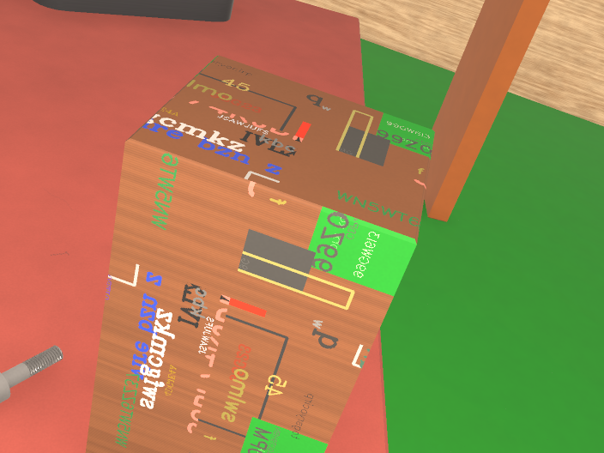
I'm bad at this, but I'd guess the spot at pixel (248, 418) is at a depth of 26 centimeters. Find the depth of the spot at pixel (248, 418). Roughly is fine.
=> Around 20 centimeters.
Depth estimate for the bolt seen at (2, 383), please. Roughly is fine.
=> Around 23 centimeters.
